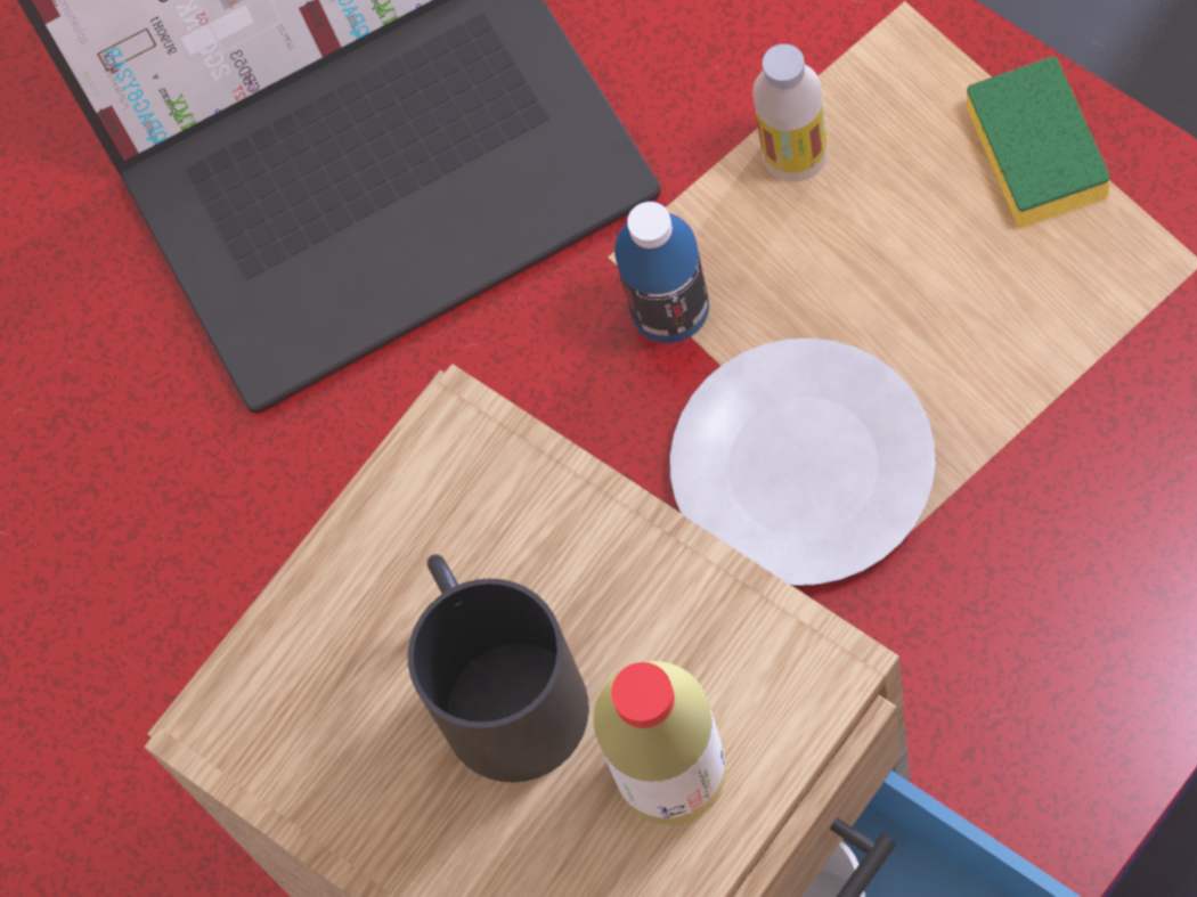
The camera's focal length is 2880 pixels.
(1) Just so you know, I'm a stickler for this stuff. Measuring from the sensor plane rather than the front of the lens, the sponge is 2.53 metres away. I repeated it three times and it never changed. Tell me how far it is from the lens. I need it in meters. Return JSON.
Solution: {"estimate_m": 2.53}
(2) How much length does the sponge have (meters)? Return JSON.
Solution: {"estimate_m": 0.14}
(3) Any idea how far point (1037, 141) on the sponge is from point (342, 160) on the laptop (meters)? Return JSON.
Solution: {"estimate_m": 0.62}
